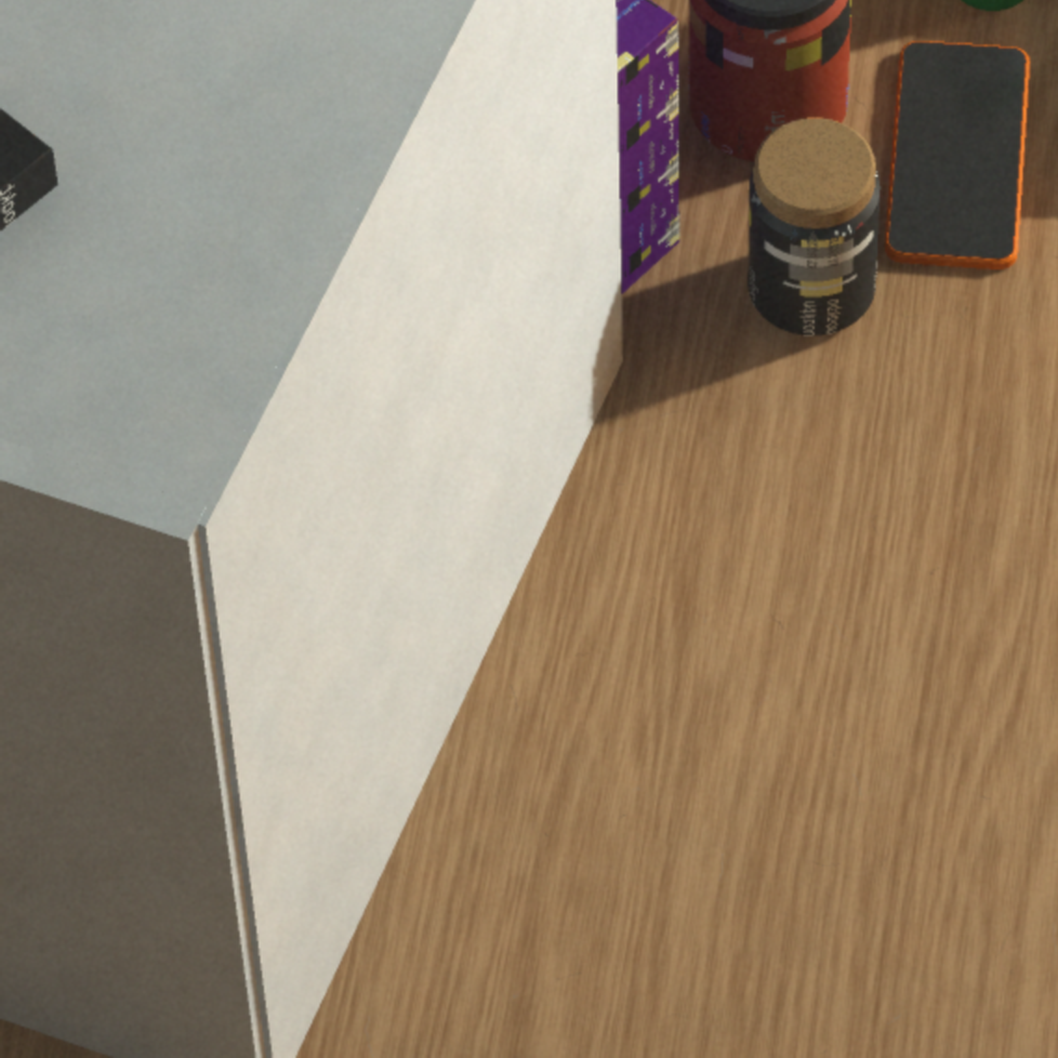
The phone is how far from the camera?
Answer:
2.95 m from the camera.
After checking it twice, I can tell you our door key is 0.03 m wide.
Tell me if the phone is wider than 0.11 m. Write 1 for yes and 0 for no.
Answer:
0
